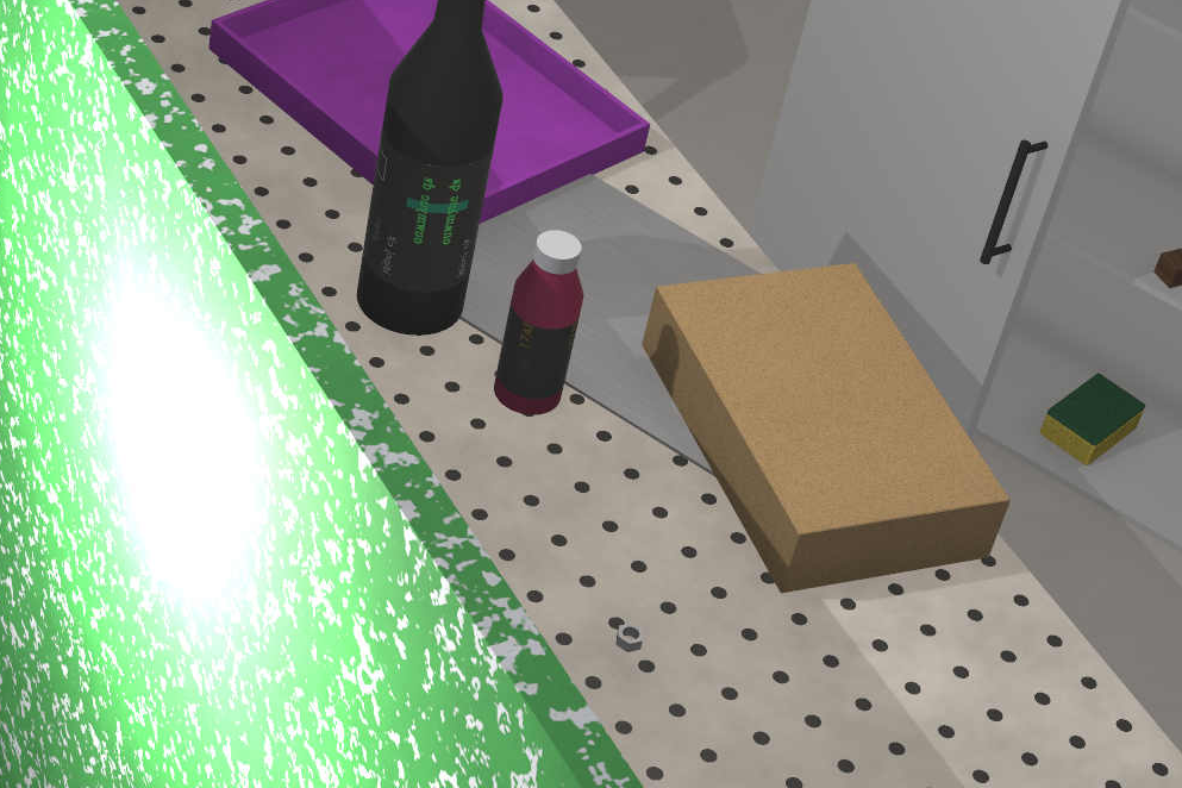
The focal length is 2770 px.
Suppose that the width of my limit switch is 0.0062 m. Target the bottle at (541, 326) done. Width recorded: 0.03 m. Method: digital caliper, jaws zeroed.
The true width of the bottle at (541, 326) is 0.03 m.
